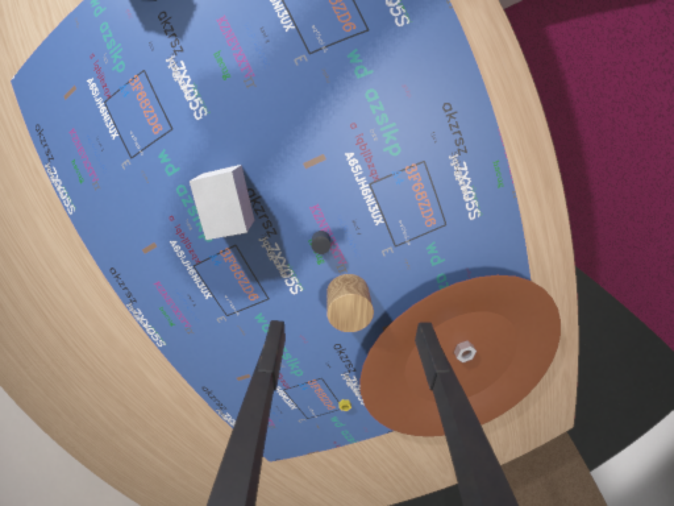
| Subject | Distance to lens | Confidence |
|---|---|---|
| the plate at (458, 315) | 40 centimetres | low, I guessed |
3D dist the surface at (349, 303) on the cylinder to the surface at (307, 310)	6 centimetres
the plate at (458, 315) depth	30 centimetres
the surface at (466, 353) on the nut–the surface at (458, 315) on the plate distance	5 centimetres
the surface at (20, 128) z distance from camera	21 centimetres
